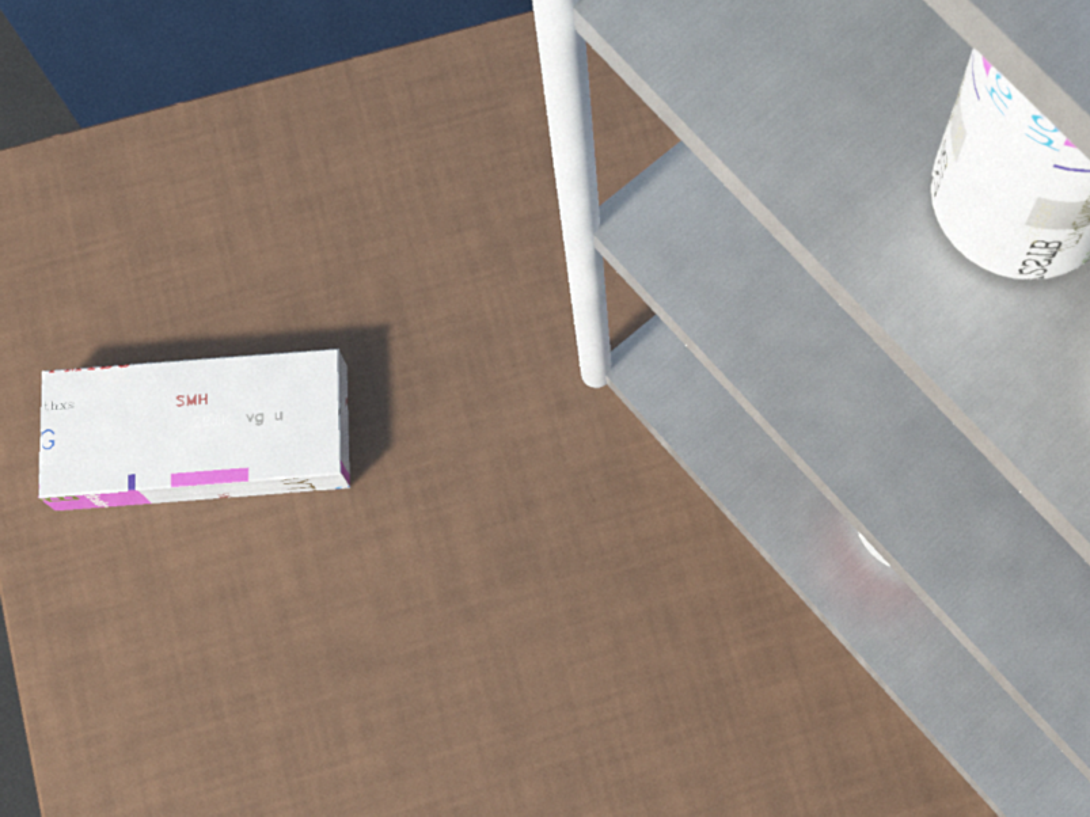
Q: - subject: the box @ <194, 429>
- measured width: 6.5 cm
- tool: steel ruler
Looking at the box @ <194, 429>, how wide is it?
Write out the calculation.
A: Actual span = 6.5 cm (your figure)
Answer: 6.5 cm
